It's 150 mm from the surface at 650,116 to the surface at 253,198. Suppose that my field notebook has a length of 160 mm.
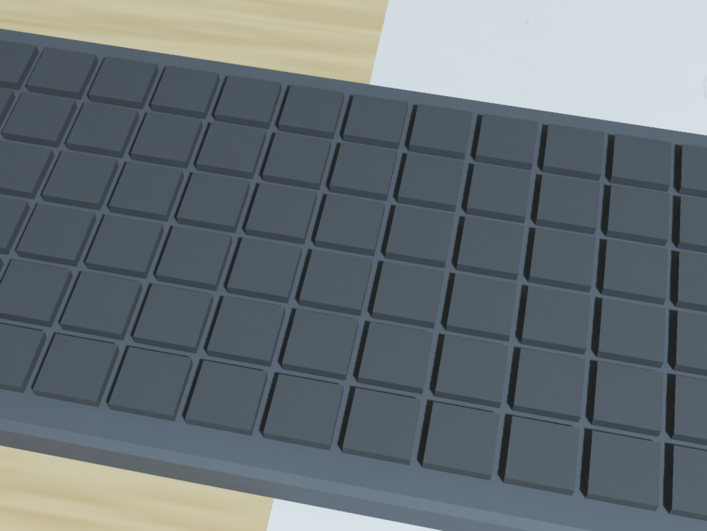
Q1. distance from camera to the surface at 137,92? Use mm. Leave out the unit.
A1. 363

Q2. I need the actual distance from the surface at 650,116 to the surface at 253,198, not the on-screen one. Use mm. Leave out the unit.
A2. 150

